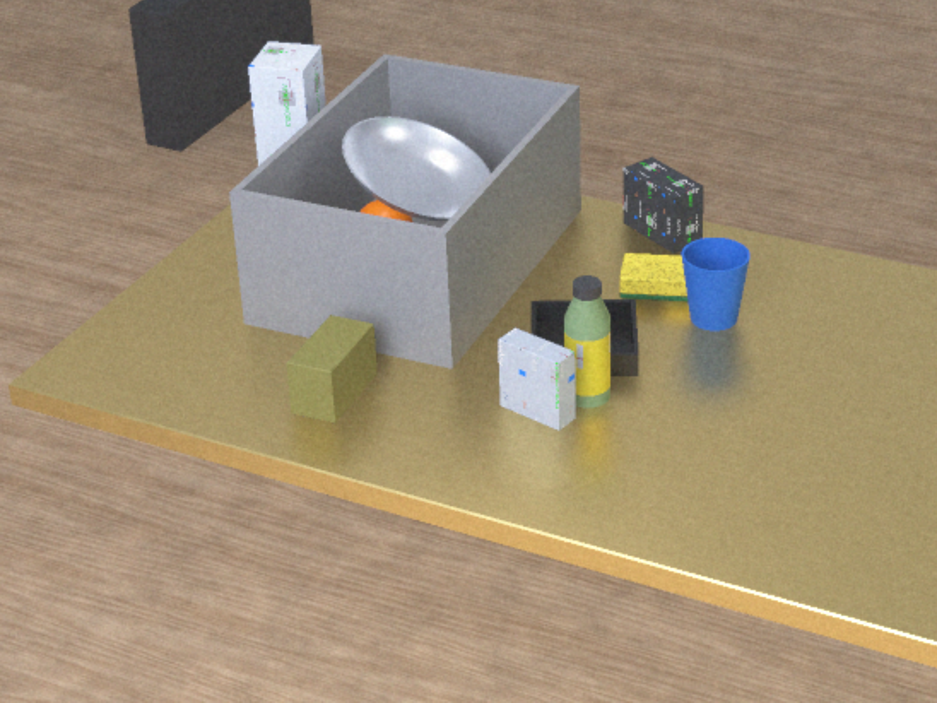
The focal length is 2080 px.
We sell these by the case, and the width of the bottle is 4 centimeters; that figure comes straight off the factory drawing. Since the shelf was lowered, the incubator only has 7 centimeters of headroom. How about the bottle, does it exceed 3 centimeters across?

Yes

